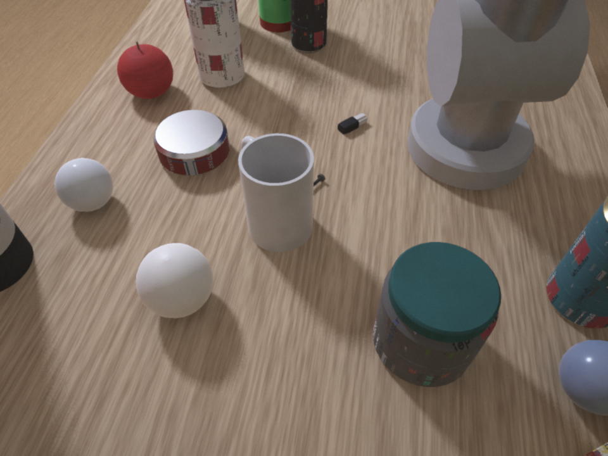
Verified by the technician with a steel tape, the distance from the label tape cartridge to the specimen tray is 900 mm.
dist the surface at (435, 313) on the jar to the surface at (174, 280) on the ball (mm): 209
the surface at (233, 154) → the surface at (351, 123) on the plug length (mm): 152
